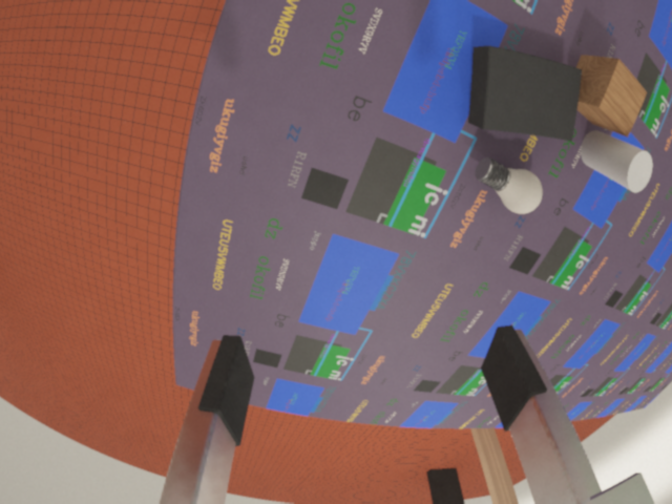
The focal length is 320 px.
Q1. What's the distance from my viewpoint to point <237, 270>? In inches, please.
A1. around 9.1 inches

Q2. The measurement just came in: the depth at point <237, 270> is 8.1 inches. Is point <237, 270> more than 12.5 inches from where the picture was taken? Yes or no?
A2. no

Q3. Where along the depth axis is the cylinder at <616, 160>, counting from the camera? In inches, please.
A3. around 5.1 inches

